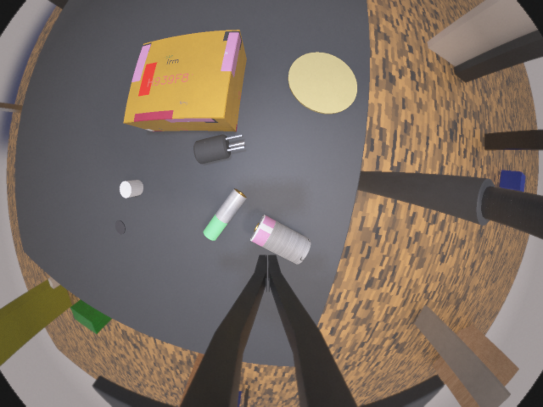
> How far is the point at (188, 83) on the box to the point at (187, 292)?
About 26.8 centimetres
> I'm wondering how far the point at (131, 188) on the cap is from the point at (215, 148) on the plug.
About 12.2 centimetres
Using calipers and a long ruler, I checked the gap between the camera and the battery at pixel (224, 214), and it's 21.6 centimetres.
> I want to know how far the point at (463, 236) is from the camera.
About 114.8 centimetres
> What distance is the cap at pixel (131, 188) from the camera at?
About 20.2 centimetres
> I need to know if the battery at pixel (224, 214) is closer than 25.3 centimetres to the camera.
Yes
